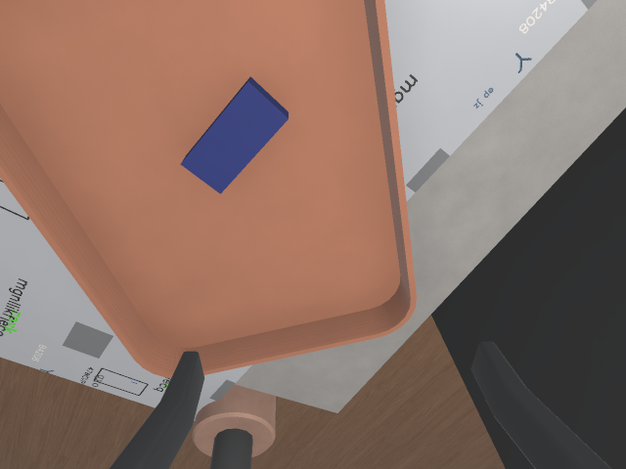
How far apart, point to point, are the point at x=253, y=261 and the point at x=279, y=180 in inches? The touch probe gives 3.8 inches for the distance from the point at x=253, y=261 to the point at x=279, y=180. 3.8 inches
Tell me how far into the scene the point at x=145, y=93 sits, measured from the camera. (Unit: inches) ~11.9 inches
